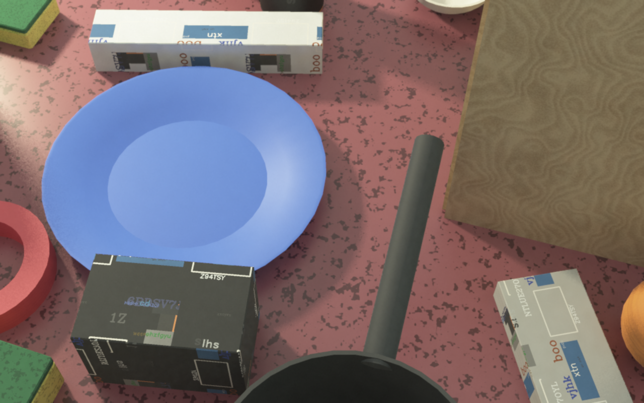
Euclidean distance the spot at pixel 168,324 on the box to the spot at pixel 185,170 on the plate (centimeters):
20
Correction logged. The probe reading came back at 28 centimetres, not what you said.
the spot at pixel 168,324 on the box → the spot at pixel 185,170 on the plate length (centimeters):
28
